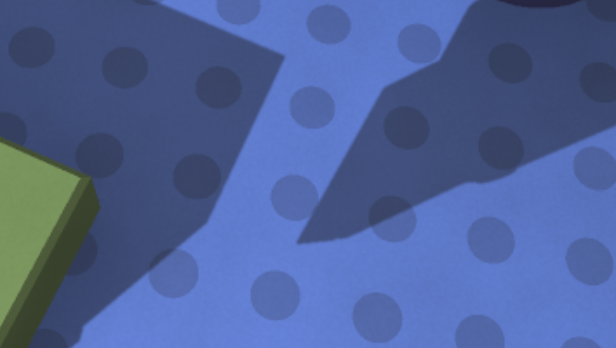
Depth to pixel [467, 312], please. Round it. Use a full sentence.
Pixel [467, 312] sits 0.19 m from the camera.
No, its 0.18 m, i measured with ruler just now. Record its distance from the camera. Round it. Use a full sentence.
The range from the camera to pixel [467, 312] is 0.18 m.
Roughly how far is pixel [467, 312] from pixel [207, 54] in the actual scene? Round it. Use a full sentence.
A string stretched from pixel [467, 312] to pixel [207, 54] would measure 0.07 m.
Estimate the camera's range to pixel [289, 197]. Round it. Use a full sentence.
In camera coordinates, pixel [289, 197] has a depth of 0.18 m.
